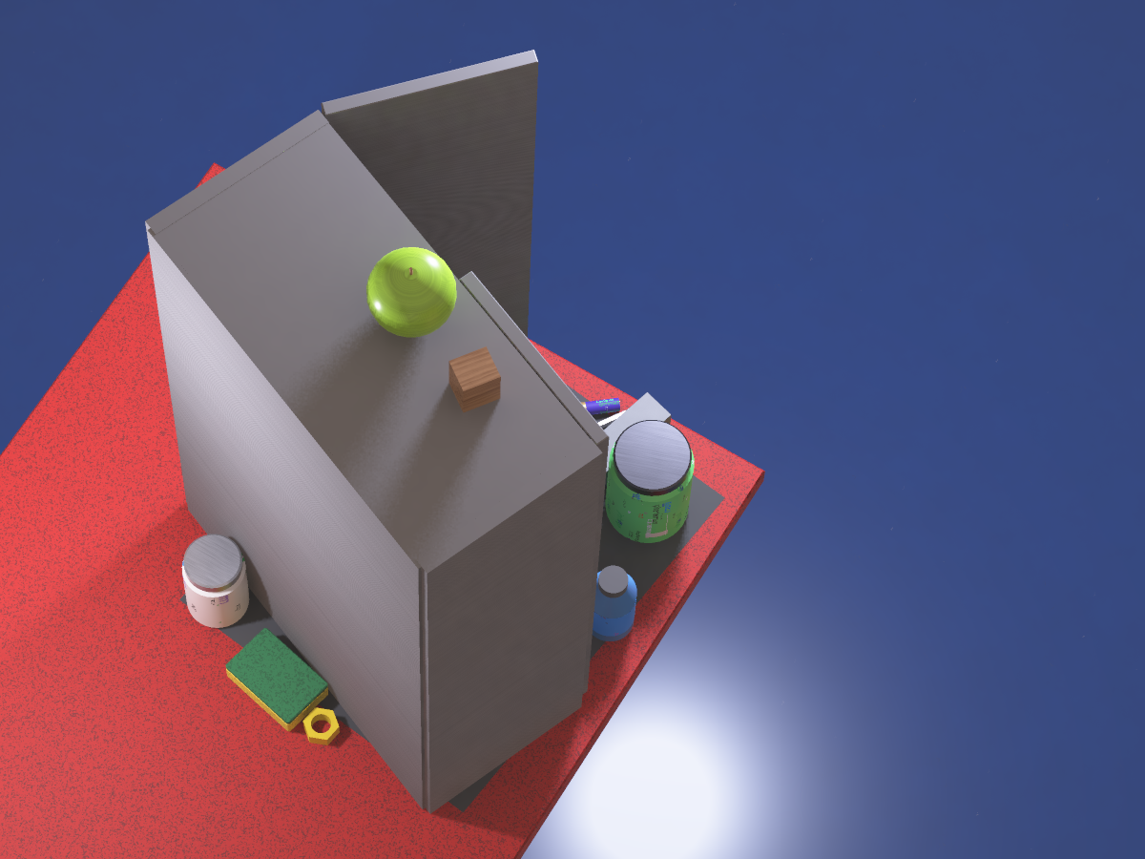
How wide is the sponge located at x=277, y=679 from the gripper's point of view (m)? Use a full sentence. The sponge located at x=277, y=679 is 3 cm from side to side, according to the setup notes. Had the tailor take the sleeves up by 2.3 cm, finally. In reality, the sponge located at x=277, y=679 is 0.03 meters wide.
